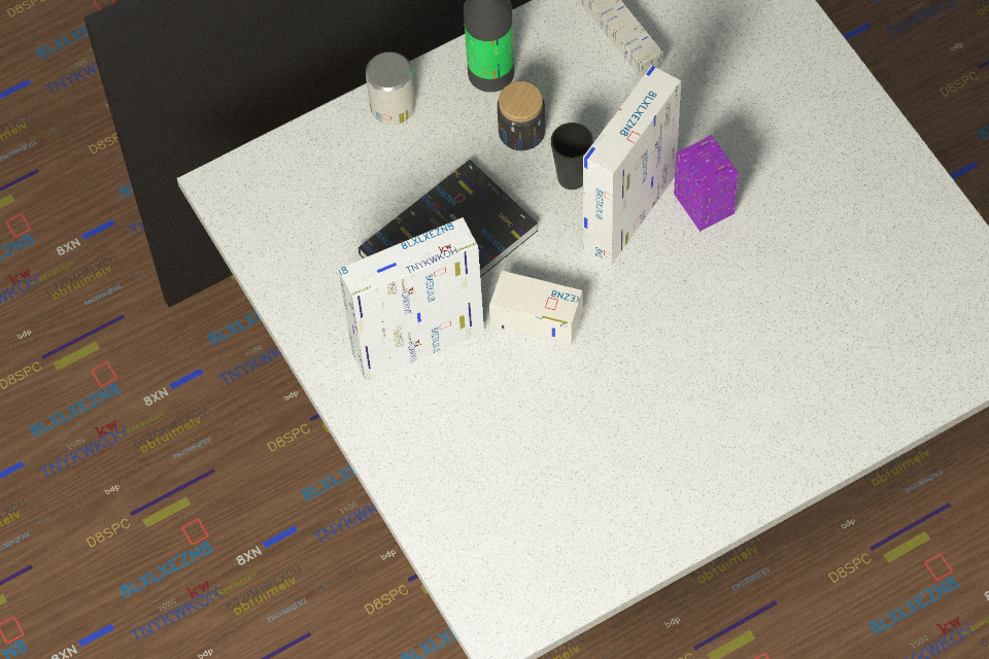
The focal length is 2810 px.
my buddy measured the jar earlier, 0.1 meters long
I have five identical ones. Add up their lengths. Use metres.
0.5 meters
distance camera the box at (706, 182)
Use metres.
roughly 3.86 meters
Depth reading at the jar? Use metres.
roughly 3.95 meters
